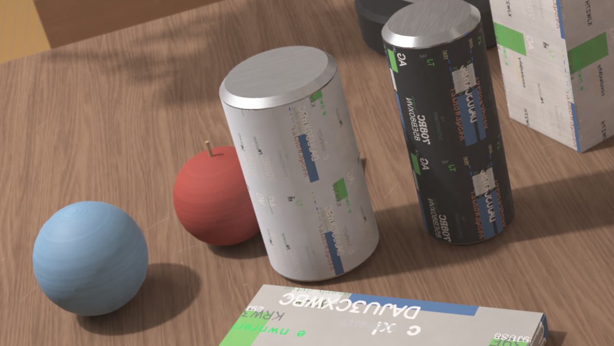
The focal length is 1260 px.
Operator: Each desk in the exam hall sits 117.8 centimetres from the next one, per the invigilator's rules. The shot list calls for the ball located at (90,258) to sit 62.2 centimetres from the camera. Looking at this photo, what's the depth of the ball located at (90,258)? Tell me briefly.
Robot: 70.1 centimetres.
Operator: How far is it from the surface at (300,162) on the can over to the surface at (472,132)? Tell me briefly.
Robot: 9.4 centimetres or so.
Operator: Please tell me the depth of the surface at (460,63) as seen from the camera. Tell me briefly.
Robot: Somewhere near 65.4 centimetres.
